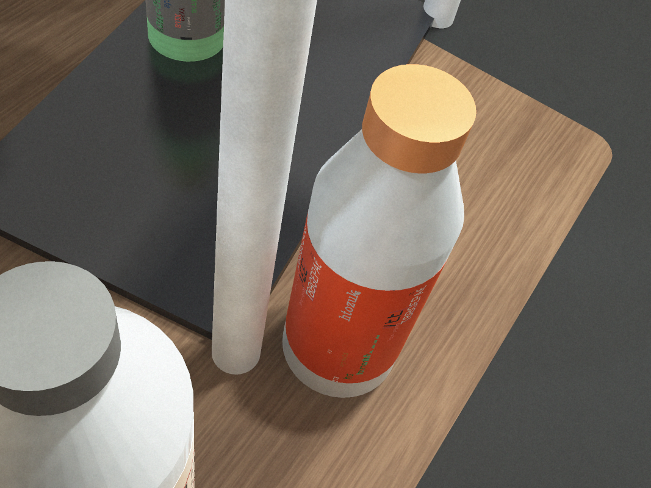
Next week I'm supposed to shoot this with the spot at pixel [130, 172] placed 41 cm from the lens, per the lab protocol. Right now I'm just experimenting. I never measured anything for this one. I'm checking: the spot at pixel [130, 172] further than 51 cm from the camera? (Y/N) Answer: N.
